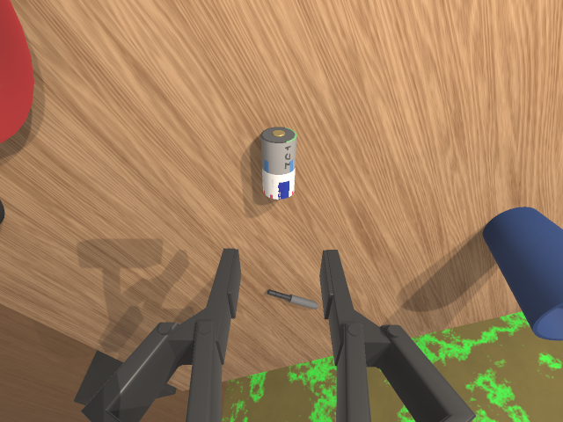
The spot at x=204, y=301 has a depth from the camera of 38 centimetres.
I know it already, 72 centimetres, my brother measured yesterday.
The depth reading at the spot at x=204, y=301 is 72 centimetres.
